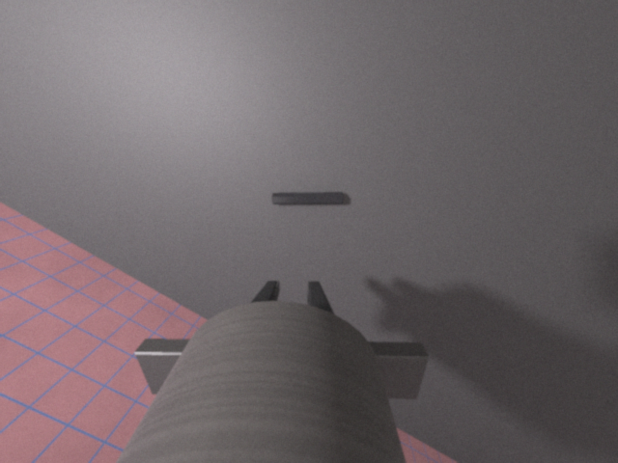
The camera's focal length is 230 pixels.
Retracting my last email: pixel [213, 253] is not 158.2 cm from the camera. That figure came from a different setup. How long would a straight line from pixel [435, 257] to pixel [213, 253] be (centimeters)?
Close to 18.5 cm.
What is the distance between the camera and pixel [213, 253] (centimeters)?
Approximately 20.1 cm.
